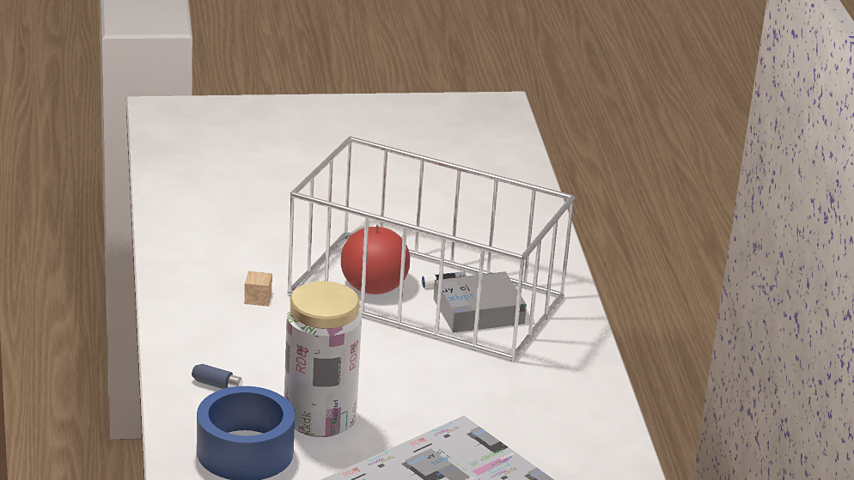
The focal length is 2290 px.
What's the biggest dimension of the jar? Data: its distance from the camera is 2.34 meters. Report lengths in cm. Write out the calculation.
Distance from the camera = 234.0 cm (your figure)
Edges: (320, 436), (325, 281)
Size in pixels = sqrt((325 - 320)^2 + (436 - 281)^2) = 155 px
Real size = distance from the camera * size in pixels / focal length = 234.0 * 155 / 2290 = 15.8 cm
